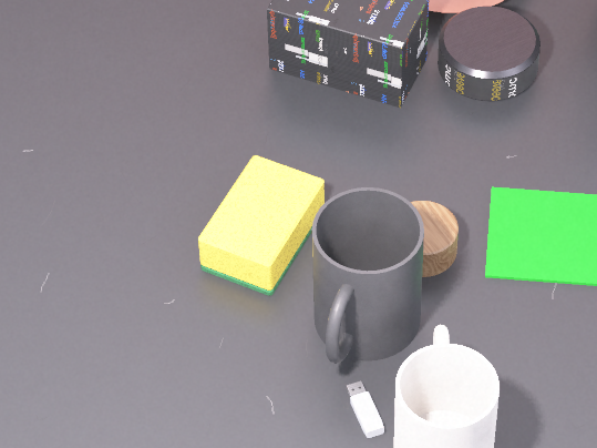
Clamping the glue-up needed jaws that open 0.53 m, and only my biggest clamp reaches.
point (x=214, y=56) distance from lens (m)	1.75
